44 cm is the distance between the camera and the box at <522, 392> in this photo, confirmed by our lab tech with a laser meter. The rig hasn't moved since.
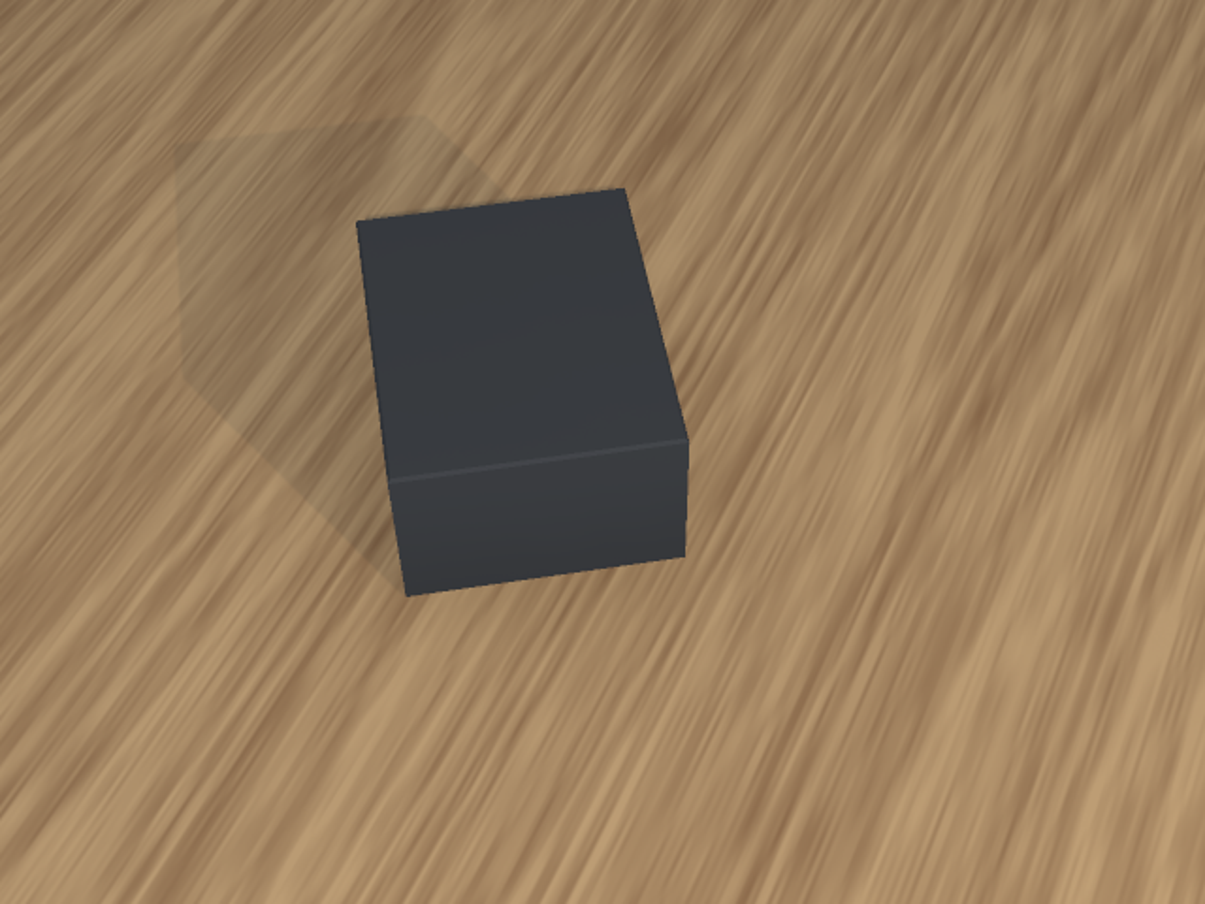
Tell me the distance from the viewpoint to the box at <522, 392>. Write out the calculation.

Depth = 44.0 cm (your figure)
No estimate is needed, so the answer is 44.0 cm.
